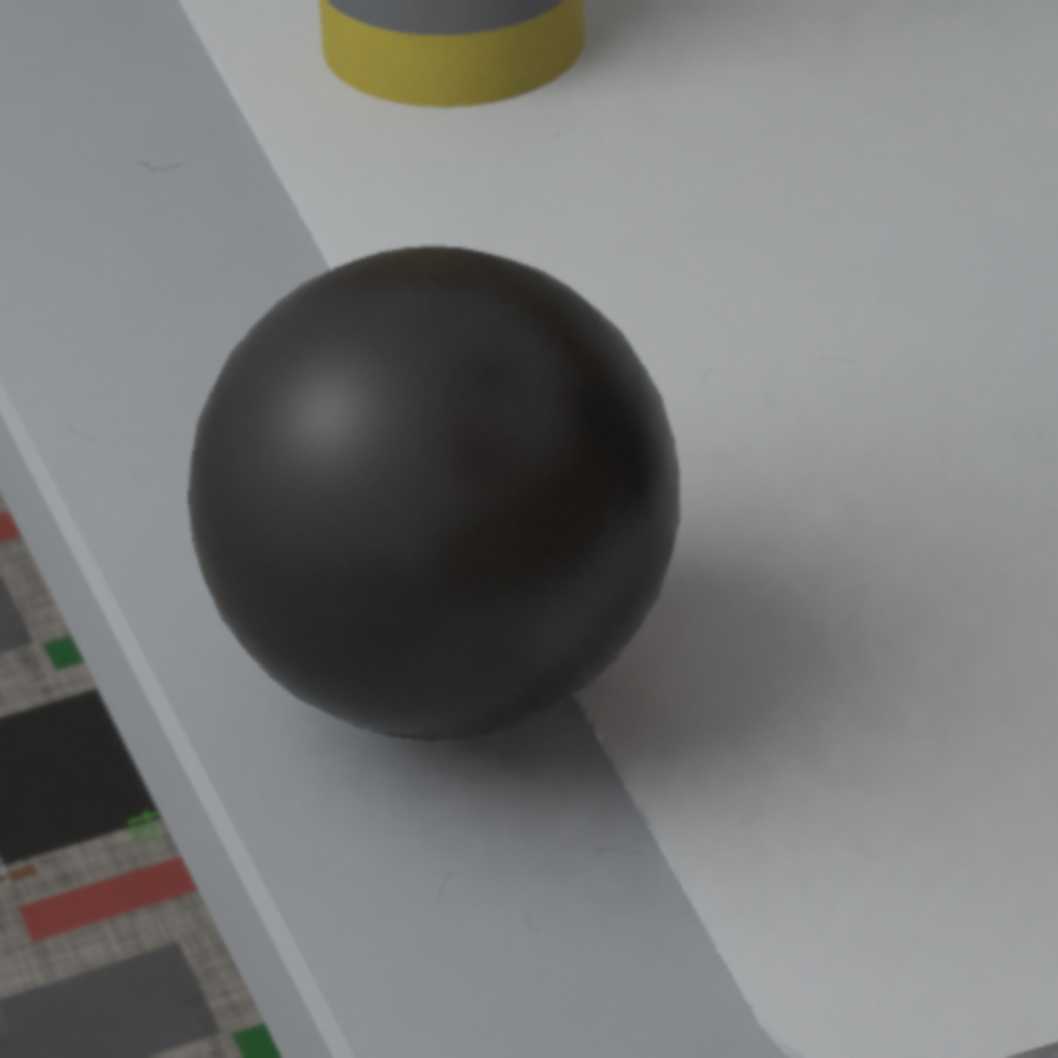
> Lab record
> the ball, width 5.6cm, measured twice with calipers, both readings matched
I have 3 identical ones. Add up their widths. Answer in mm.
168 millimeters
